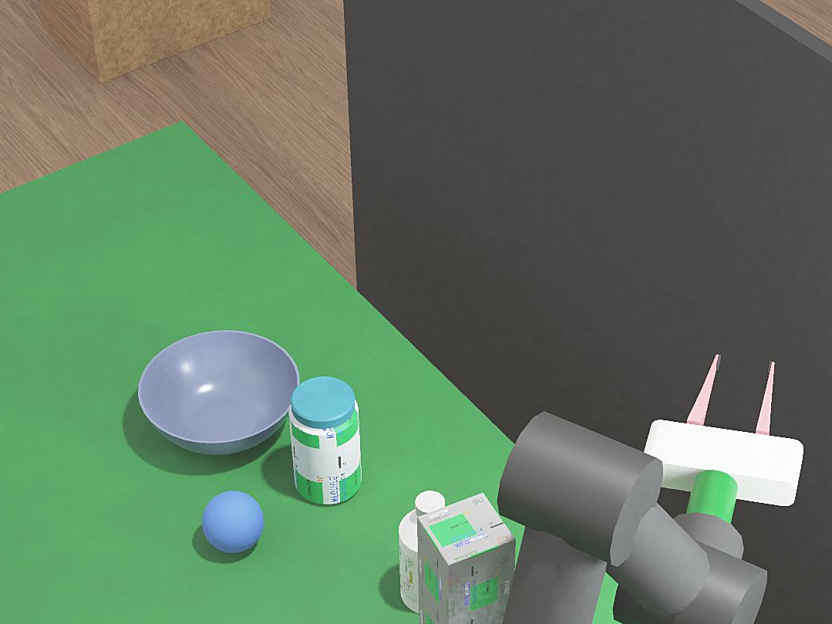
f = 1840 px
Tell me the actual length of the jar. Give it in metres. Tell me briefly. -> Around 0.15m, longest side.
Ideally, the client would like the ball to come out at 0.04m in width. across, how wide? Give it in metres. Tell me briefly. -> roughly 0.06m
